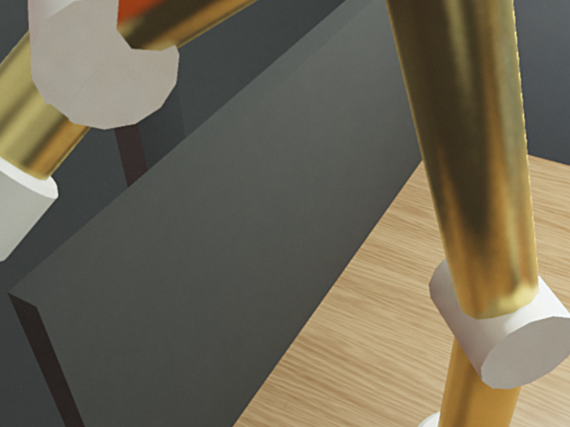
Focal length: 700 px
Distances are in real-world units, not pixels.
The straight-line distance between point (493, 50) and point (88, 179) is 218.5 centimeters.
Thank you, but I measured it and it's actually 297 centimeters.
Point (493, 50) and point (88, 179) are 297 centimeters apart.
